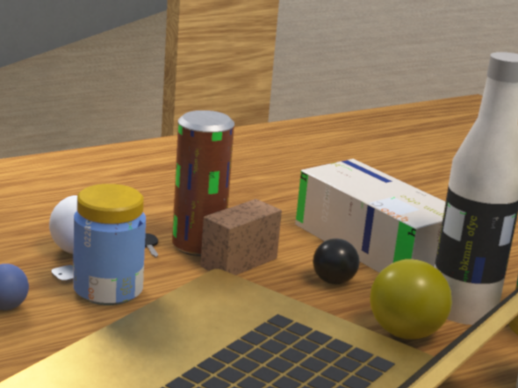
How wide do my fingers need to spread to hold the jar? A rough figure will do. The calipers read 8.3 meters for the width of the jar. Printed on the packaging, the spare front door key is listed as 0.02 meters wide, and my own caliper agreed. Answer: It looks closer to 0.06 meters, so I'd double-check that 8.3 meters.
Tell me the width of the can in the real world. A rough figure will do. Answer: 0.05 meters
